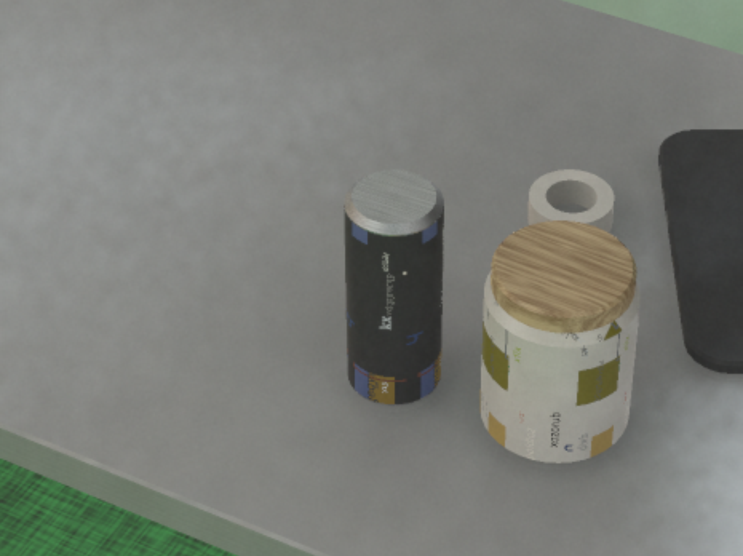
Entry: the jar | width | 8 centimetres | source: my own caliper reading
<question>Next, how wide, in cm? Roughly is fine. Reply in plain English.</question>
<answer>The width of the jar is 8 centimetres.</answer>
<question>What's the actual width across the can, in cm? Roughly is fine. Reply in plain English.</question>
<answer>The can measures 5 centimetres across.</answer>
